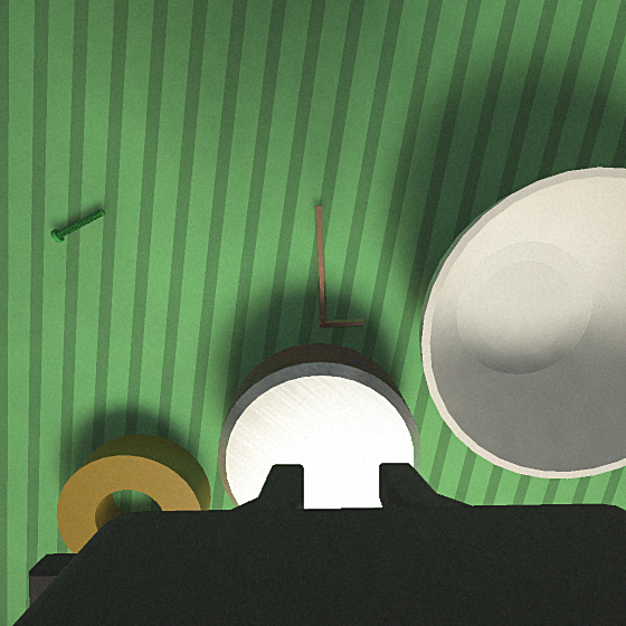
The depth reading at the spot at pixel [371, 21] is 0.175 meters.
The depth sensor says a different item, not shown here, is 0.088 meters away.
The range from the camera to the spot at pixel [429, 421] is 0.215 meters.
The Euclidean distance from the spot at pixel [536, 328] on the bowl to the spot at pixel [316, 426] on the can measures 0.11 meters.
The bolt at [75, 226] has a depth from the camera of 0.187 meters.
